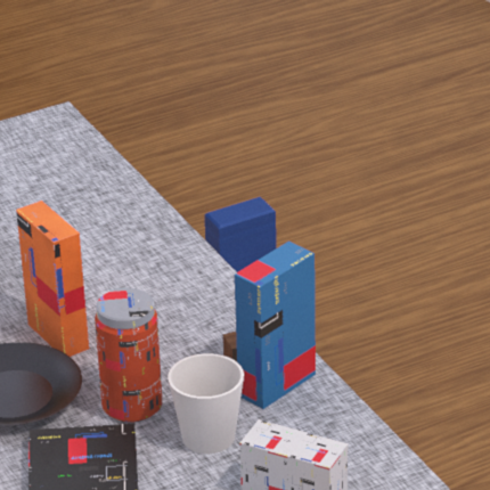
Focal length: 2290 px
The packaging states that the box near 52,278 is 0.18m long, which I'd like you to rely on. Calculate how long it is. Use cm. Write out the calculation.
Physical size ~ 18.0 cm (your figure)
Answer: 18.0 cm
